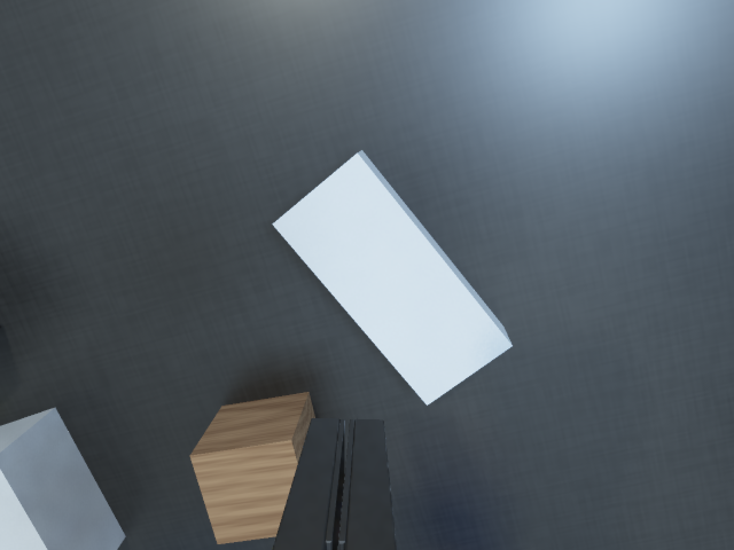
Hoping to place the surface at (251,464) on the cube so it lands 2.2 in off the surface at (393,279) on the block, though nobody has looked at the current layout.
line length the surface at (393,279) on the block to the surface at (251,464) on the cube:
2.9 in
